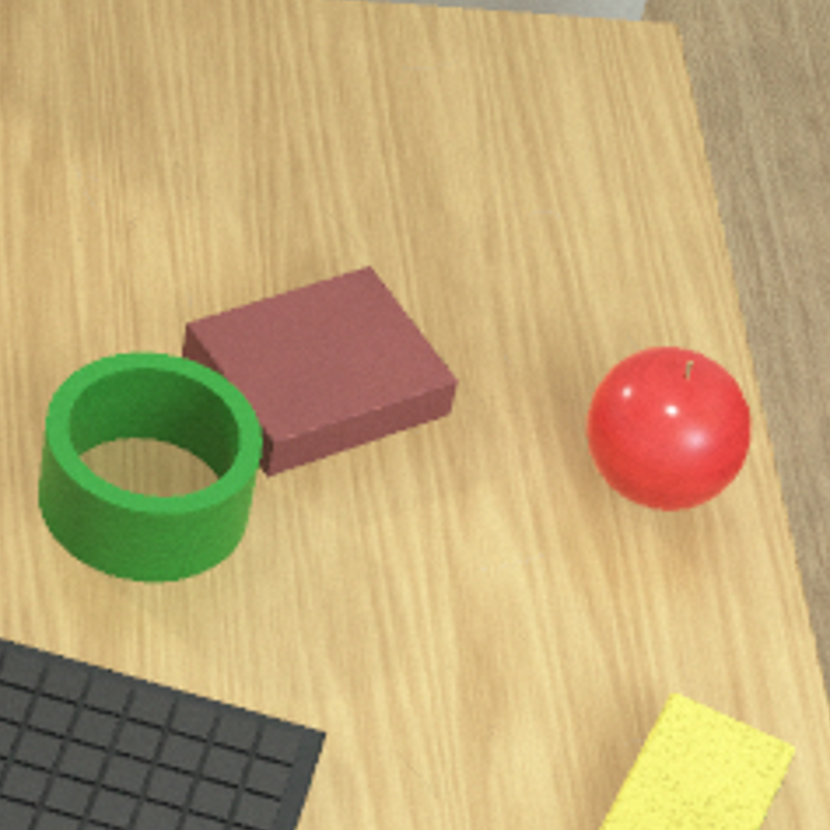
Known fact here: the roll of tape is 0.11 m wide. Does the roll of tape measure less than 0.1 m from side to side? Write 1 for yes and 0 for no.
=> 0
